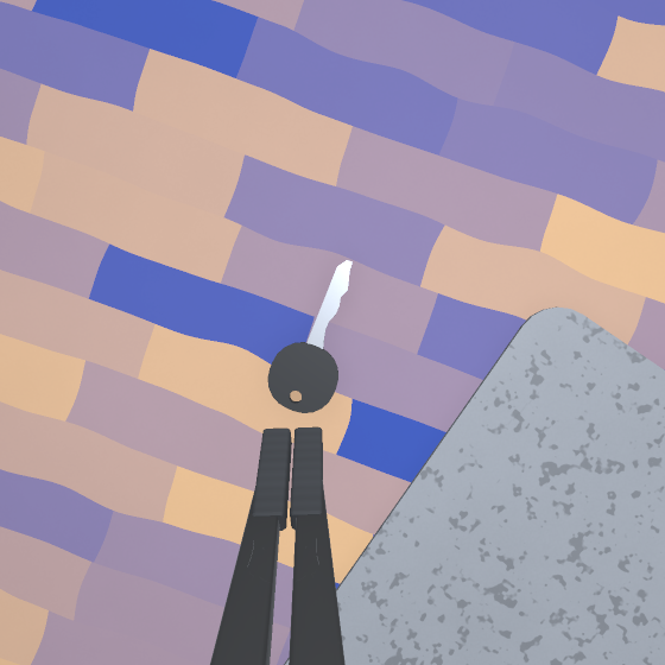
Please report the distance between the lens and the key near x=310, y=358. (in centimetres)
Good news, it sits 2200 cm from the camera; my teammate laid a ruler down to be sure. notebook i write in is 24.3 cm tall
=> That 2200 cm doesn't fit this picture. I'd estimate 13.5 cm.
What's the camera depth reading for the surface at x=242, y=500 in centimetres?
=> Its depth is about 14 cm.
